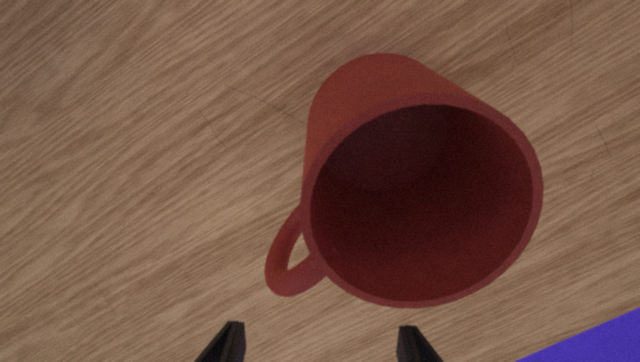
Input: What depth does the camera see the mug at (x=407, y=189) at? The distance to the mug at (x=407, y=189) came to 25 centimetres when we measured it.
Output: 25 centimetres
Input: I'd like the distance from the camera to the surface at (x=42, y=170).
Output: roughly 25.7 centimetres
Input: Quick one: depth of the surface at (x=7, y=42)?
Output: roughly 22.6 centimetres
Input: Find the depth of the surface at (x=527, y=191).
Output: roughly 14.8 centimetres
